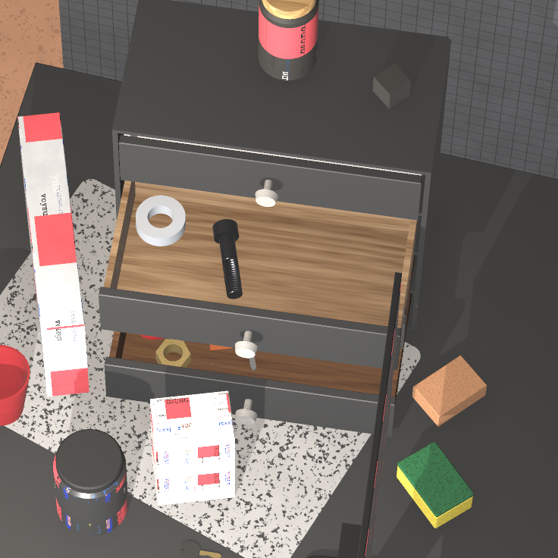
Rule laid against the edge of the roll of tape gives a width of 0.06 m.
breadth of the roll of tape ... 0.06 m
